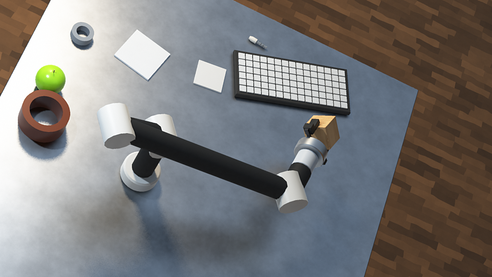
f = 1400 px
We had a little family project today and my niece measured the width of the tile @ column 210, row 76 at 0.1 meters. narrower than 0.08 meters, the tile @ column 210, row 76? no
